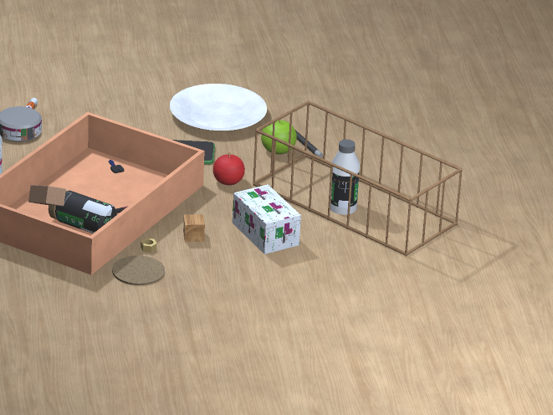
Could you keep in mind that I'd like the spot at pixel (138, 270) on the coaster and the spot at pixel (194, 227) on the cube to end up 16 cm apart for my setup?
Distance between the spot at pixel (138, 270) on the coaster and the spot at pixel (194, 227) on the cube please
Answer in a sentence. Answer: I get 15 cm.
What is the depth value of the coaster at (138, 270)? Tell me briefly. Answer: Roughly 513 cm from the viewpoint.
